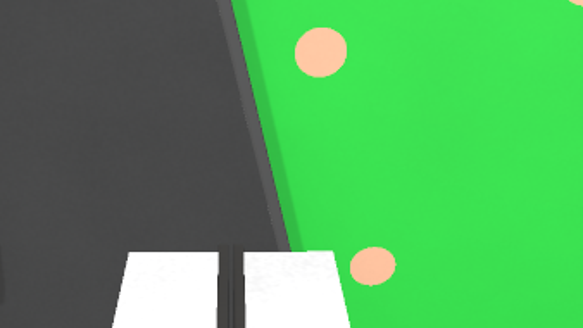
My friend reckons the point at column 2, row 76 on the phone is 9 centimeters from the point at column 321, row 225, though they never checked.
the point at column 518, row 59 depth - 14 centimeters.
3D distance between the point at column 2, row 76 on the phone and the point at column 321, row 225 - 7 centimeters.
